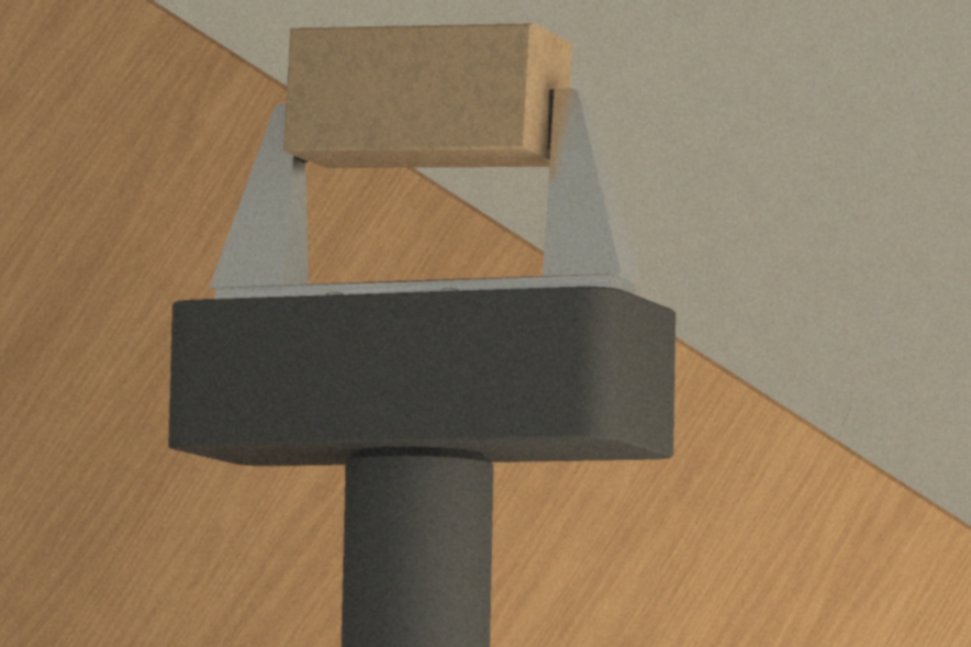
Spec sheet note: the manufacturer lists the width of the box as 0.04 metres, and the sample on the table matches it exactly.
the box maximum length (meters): 0.07
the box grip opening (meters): 0.04
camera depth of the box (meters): 1.28
